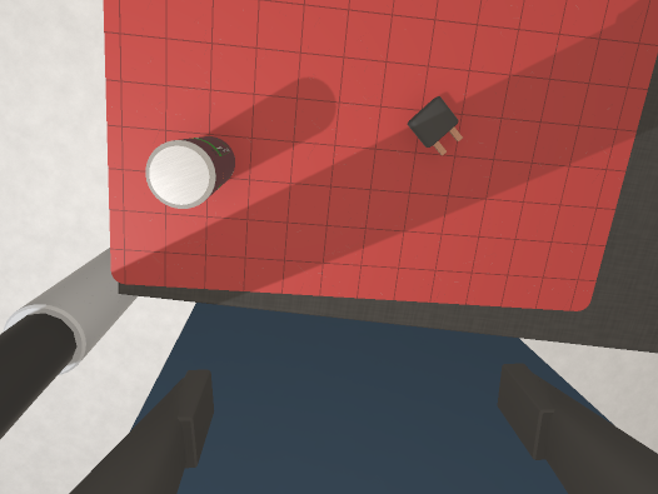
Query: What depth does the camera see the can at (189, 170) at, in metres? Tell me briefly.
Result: That's 0.303 m.
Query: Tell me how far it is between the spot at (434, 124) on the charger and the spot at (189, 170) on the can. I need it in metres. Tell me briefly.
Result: It comes to 0.26 m.
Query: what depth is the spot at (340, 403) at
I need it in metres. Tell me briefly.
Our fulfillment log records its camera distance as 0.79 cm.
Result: Roughly 0.787 m. The 0.79 cm figure must have the wrong number or unit.
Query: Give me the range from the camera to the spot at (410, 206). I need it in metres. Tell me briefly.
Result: Depth: 0.468 m.
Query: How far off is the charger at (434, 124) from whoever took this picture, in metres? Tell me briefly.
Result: The camera is 0.427 m from the charger at (434, 124).
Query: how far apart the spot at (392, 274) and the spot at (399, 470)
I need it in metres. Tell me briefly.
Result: roughly 0.356 m
